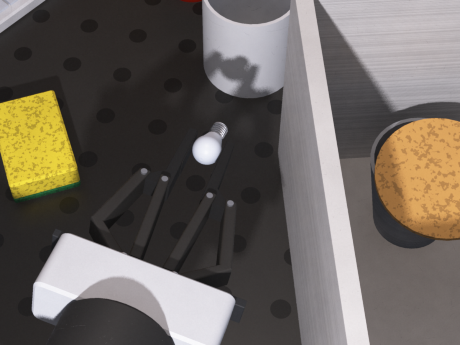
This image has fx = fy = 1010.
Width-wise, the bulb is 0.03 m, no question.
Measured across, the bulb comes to 0.03 m.
